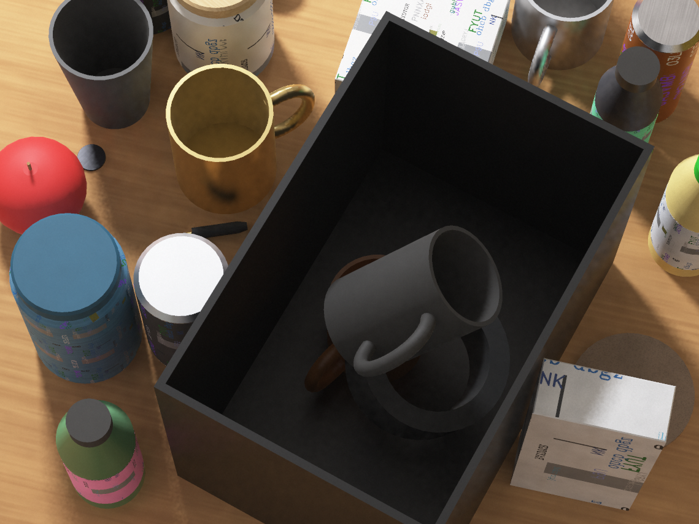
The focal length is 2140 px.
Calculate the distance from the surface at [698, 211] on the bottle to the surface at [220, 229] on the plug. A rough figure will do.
About 1 ft
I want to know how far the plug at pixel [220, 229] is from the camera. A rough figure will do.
About 5 ft
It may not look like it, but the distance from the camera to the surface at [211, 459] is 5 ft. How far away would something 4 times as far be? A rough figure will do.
20 ft
